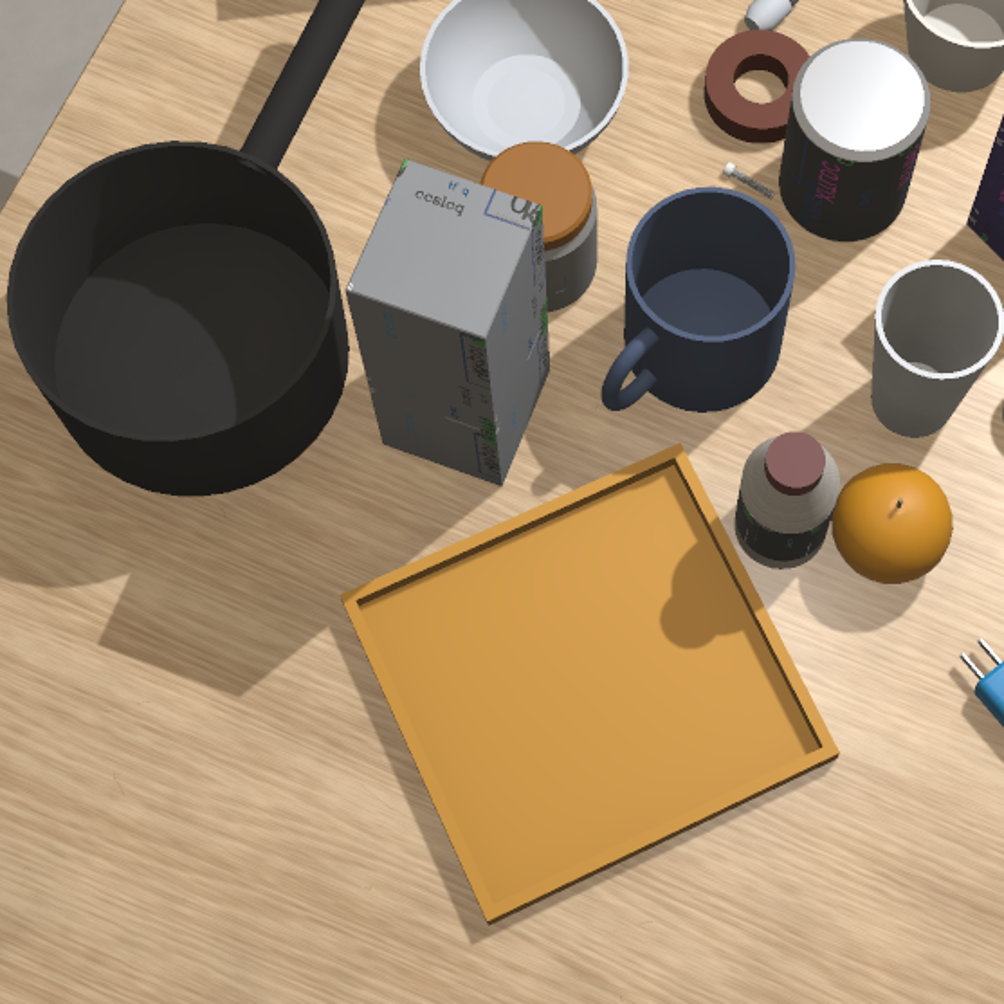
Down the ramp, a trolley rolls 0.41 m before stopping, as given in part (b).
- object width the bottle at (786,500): 0.05 m.
